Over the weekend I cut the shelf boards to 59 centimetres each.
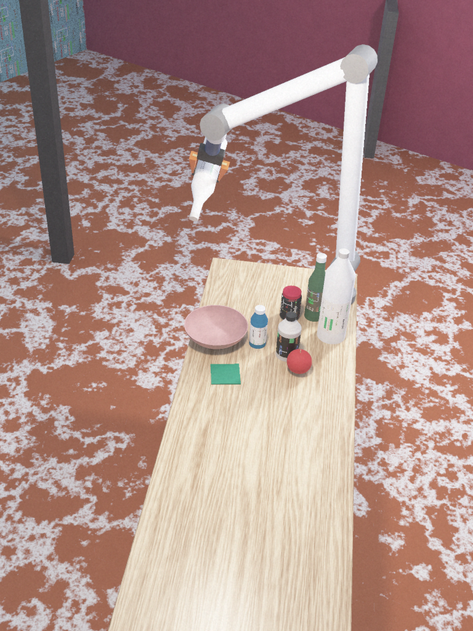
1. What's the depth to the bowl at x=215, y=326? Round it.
238 centimetres
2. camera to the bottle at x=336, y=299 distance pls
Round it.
225 centimetres
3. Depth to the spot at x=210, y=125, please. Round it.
216 centimetres
